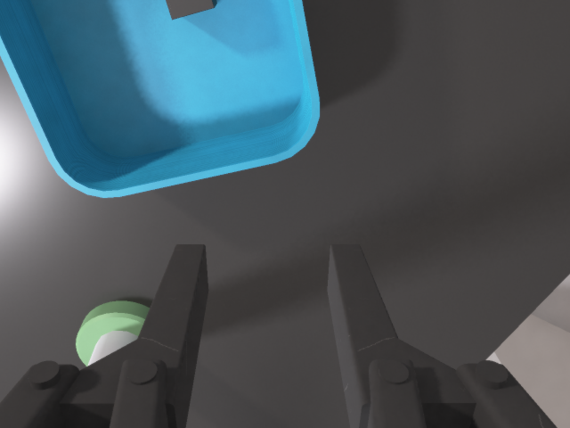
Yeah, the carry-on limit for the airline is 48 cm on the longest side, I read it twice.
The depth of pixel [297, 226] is 47 cm.
